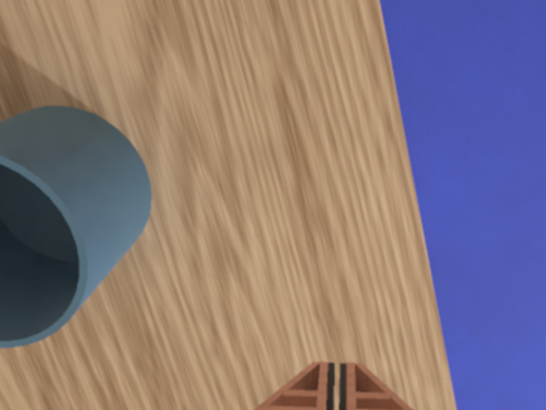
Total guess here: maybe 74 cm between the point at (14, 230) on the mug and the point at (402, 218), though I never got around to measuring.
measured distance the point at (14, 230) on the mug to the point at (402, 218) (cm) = 19
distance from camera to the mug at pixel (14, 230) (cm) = 31
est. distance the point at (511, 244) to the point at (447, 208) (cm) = 4
